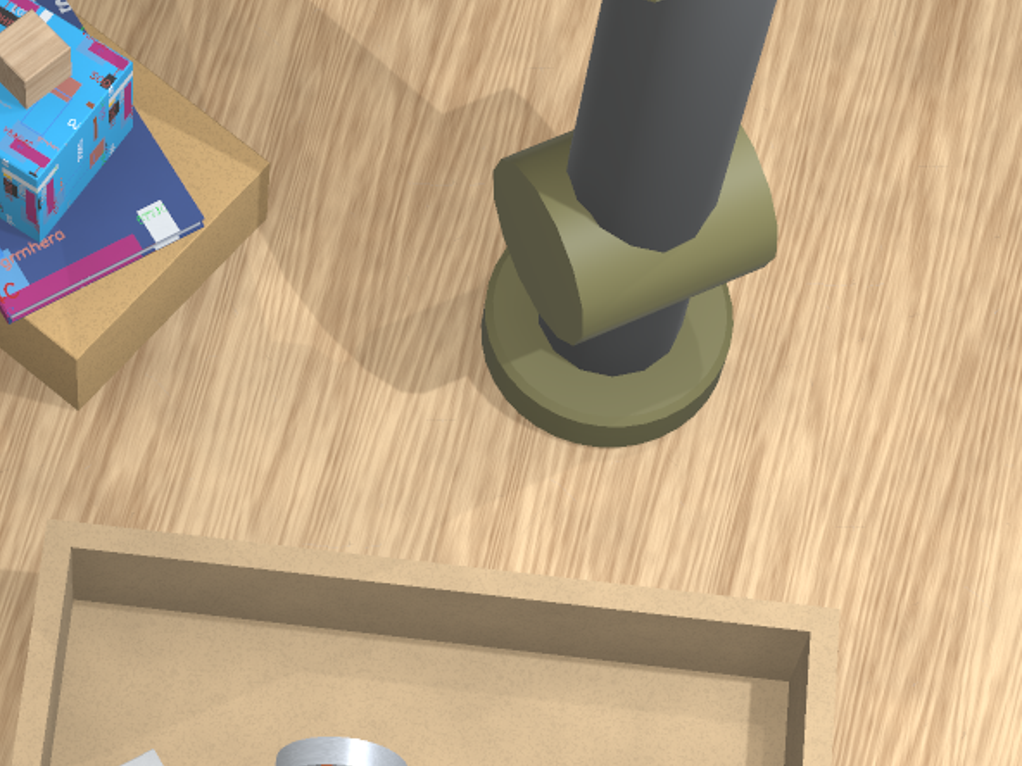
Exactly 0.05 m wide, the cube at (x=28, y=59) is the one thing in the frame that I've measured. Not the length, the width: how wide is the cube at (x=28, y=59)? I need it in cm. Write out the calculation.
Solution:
Real size = 5.0 cm (your figure)
So the width is 5.0 cm.
